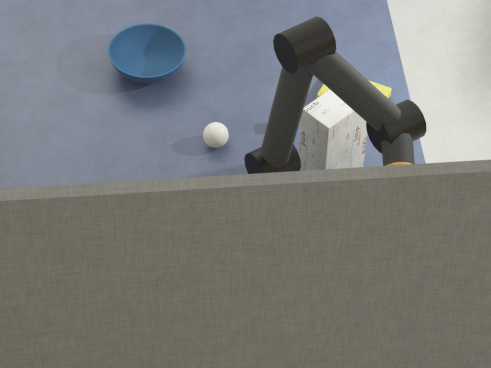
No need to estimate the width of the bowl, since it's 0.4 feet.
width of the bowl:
0.4 feet.
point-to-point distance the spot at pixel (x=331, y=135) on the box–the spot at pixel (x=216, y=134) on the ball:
0.7 feet.
